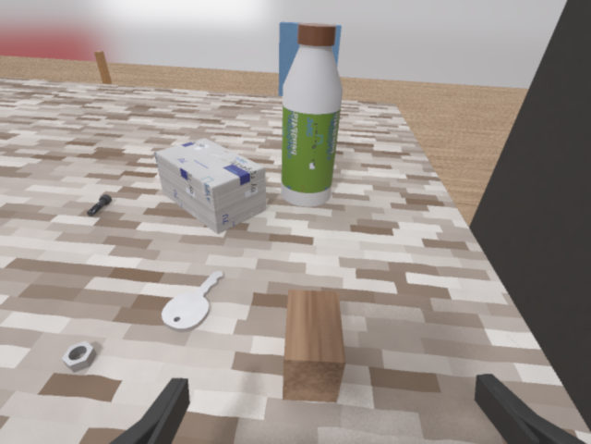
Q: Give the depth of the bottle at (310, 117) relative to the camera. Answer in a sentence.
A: The bottle at (310, 117) sits 26.6 cm from the camera.
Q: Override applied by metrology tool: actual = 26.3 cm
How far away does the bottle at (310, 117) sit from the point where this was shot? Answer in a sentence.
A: Measured from the camera, the bottle at (310, 117) is 26.3 cm away.
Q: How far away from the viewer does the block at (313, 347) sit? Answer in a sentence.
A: The z-distance from the camera to the block at (313, 347) is 14.8 cm.
